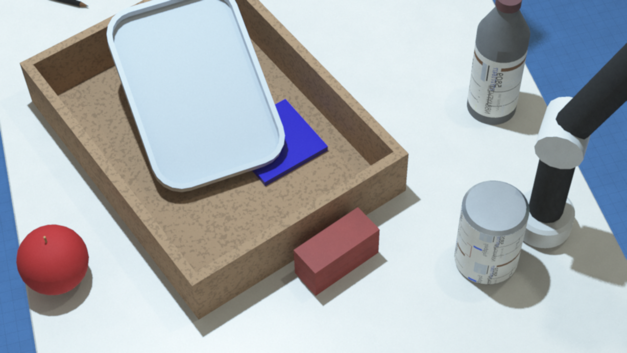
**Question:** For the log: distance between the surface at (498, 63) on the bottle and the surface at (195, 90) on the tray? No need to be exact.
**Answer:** 37 cm

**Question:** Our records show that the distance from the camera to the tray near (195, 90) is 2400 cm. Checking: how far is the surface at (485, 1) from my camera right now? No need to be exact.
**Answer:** 163 cm

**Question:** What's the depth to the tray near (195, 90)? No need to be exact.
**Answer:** Roughly 146 cm. The 2400 cm figure must have the wrong number or unit.

